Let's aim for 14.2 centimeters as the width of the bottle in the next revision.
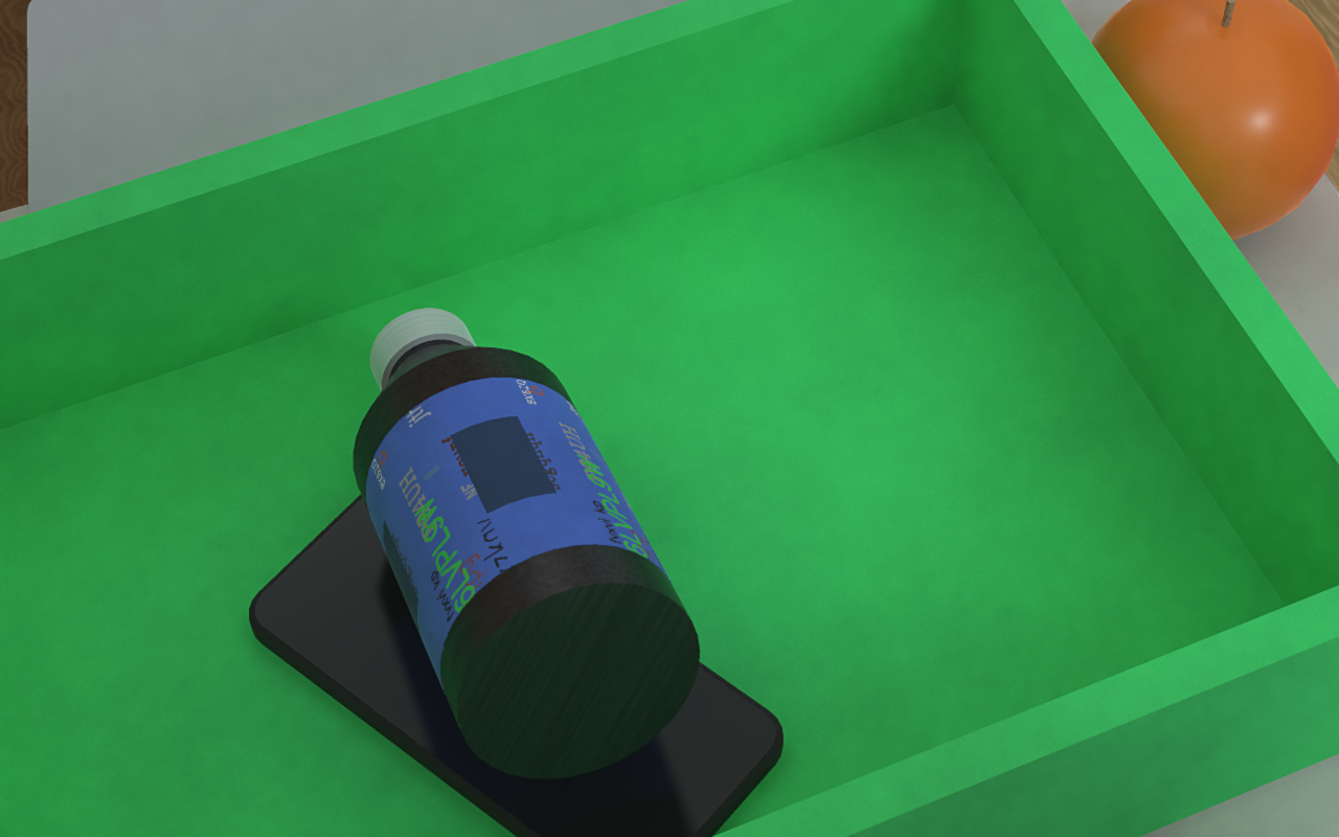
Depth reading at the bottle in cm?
63.4 centimeters
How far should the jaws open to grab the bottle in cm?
6.1 centimeters
